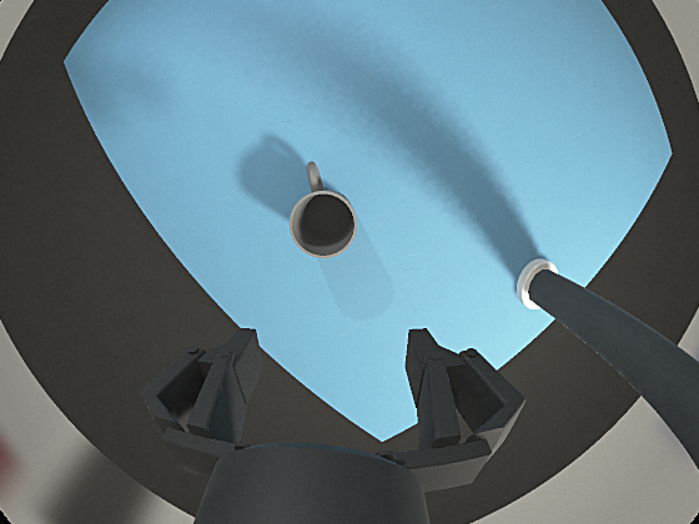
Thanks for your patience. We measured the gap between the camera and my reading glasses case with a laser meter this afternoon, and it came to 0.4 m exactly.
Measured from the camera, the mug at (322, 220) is 0.363 m away.
